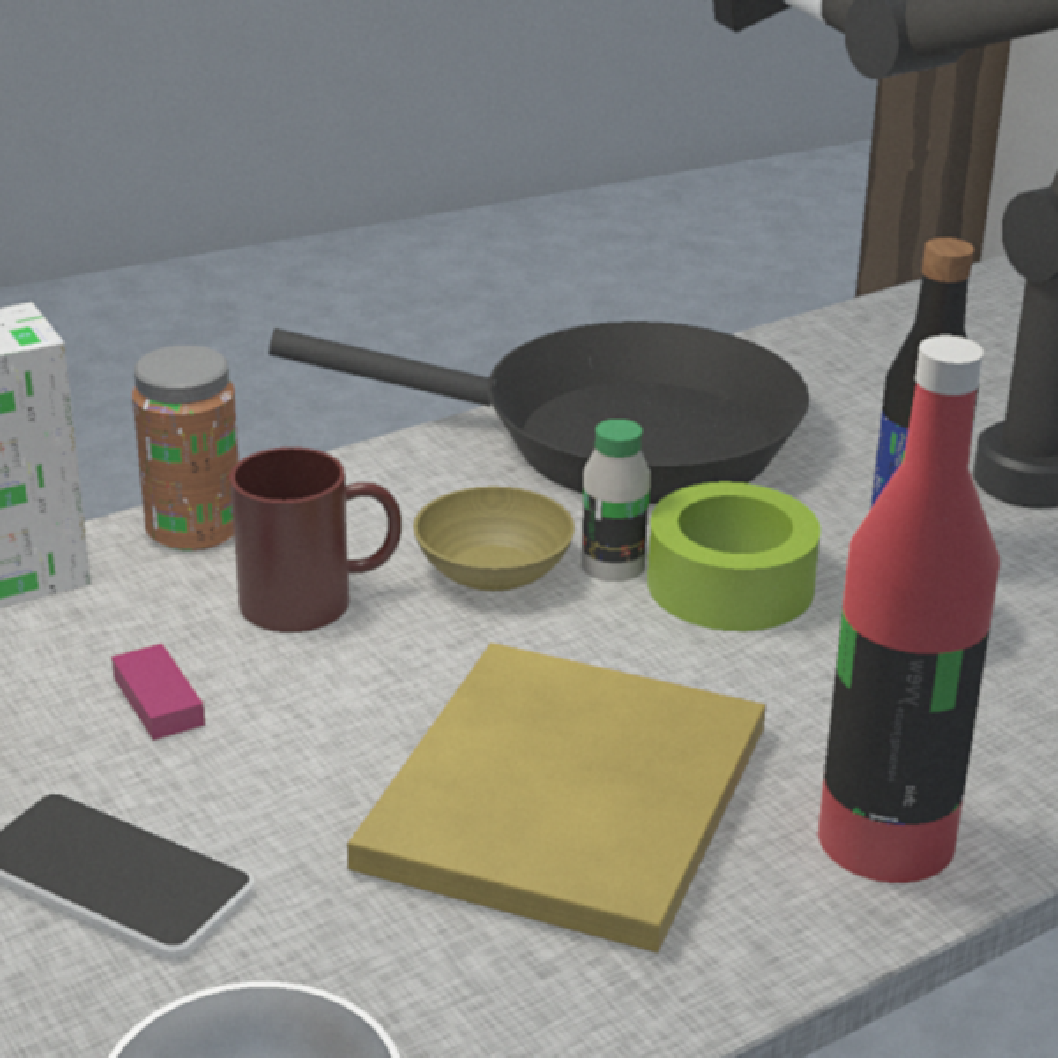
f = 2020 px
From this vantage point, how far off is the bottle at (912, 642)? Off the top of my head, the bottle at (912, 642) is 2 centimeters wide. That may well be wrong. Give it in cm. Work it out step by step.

True size ≈ 7.5 cm
Edges: (842, 601), (991, 618)
Size in the image = √((991 - 842)² + (618 - 601)²) = 150 px
Distance = focal length · true size / size in the image = 2020 · 7.5 / 150 = 101.0 cm
